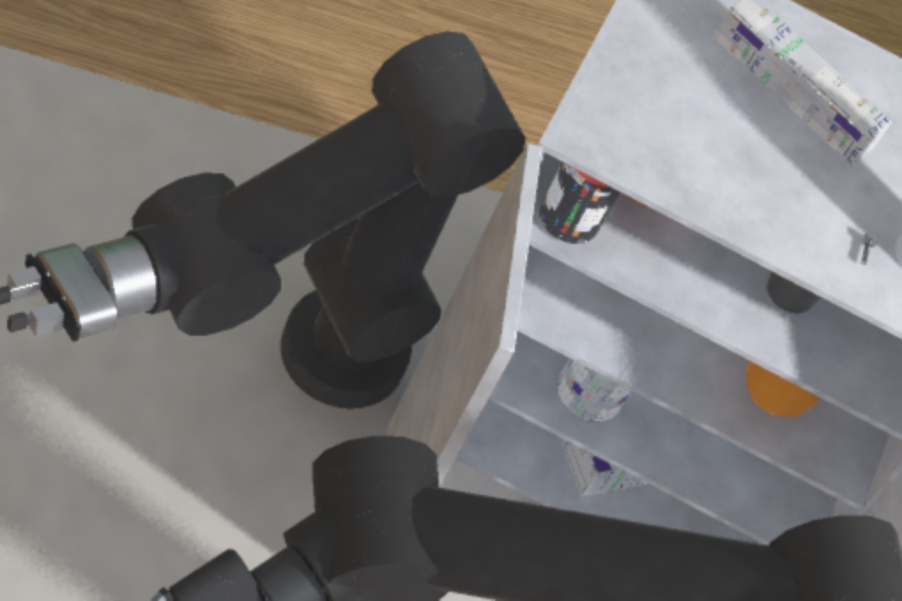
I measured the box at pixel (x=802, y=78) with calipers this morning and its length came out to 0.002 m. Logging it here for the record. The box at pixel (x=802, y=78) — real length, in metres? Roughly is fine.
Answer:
It looks closer to 0.2 m, so I'd double-check that 0.002 m.
